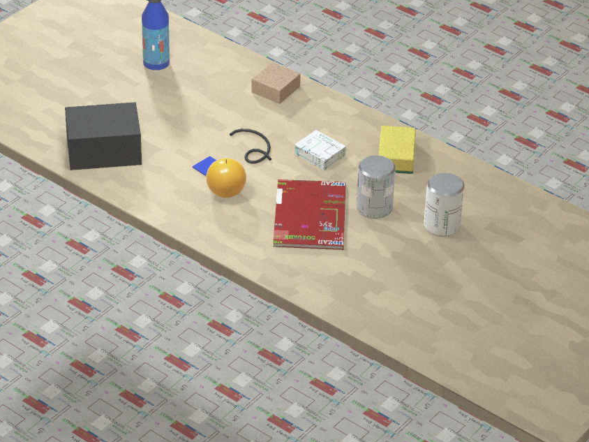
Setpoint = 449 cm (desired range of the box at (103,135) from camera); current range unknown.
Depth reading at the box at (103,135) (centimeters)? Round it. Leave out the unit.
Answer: 402
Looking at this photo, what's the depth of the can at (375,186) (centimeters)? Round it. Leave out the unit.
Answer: 391
